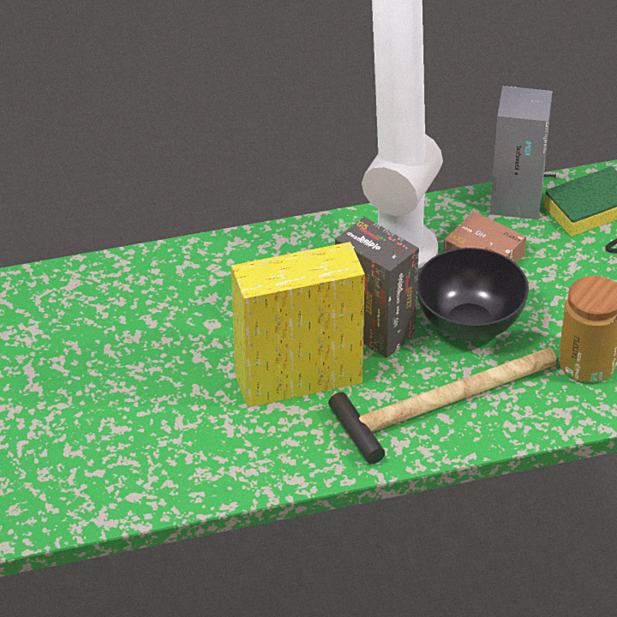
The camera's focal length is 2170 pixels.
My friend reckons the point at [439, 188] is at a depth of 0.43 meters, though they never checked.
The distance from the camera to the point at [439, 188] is 4.37 meters.
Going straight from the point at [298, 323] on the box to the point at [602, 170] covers 0.61 meters.
